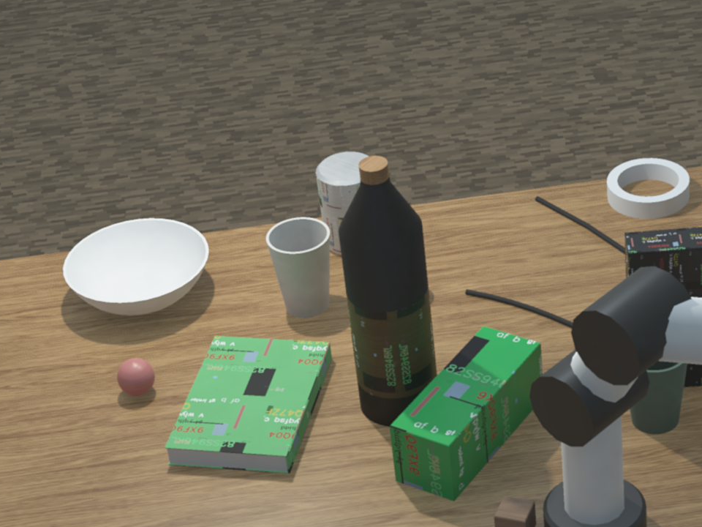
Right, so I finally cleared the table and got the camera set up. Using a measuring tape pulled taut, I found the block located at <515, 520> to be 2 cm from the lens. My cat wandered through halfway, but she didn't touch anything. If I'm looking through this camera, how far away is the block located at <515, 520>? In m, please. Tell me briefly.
I think there's been a mix-up: it looks like 2.01 meters, not 2 cm.
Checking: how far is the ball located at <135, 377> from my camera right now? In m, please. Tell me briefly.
2.27 meters or so.
